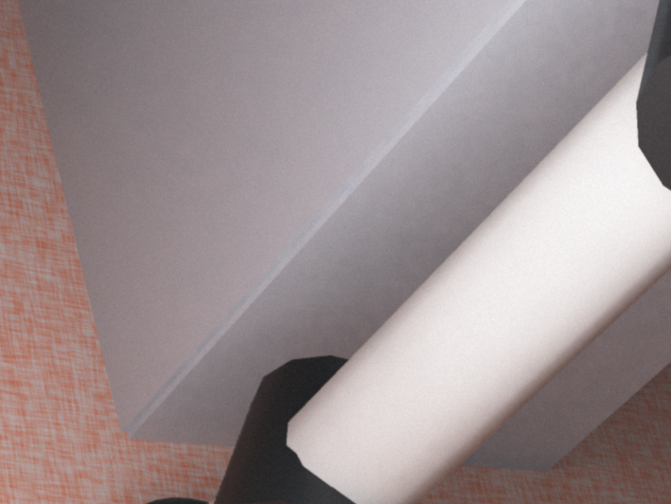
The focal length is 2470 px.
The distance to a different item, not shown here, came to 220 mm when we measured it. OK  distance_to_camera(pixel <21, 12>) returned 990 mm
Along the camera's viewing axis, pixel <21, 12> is 990 mm out.
